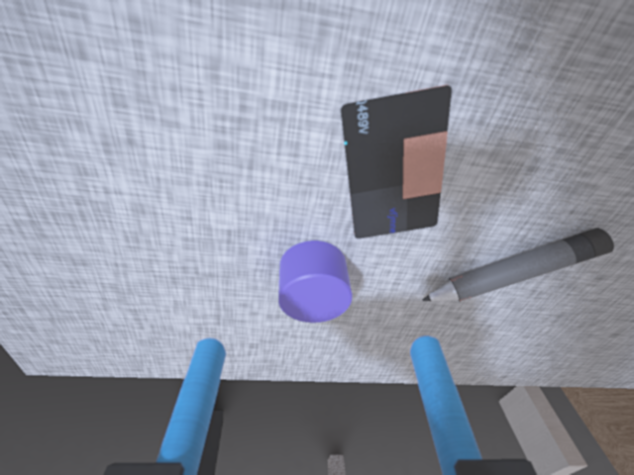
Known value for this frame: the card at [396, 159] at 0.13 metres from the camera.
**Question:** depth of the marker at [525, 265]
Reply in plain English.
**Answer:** The camera is separated from the marker at [525, 265] by 0.161 metres.

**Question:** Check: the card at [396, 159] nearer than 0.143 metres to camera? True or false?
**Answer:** true

